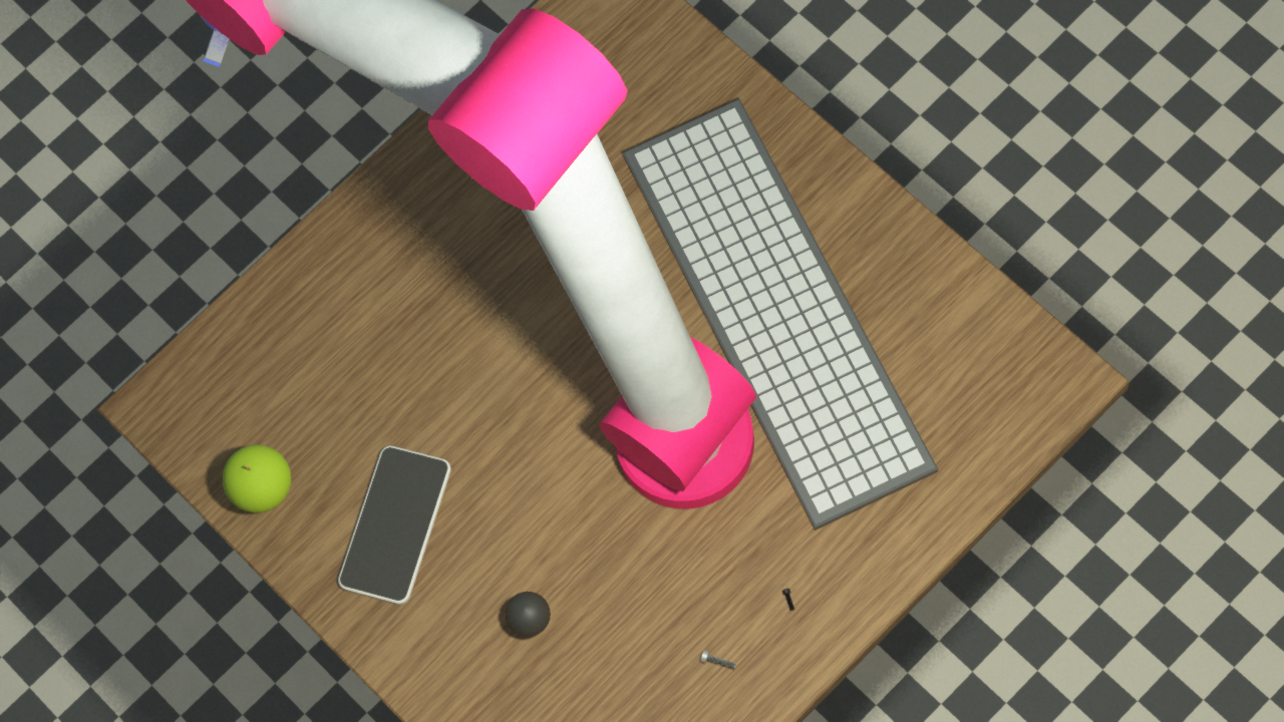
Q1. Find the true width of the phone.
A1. 0.07m

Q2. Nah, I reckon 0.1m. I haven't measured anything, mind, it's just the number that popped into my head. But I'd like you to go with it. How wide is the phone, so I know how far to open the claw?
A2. 0.07m

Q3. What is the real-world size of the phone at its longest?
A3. 0.15m

